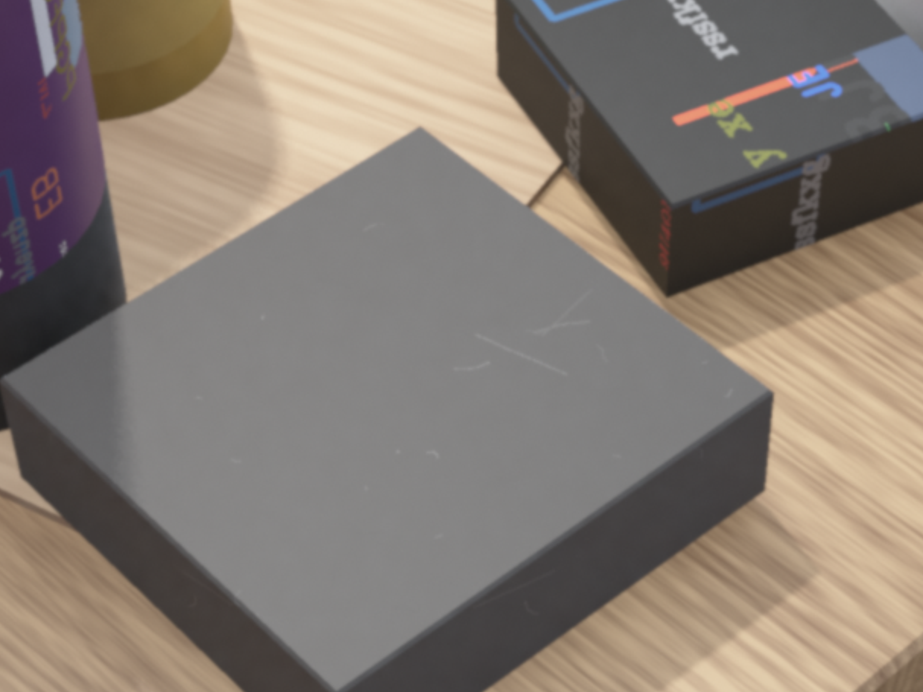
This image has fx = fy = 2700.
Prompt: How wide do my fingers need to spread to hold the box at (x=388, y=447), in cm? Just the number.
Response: 12

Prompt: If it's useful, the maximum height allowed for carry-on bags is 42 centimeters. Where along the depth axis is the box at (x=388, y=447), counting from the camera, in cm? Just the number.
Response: 55

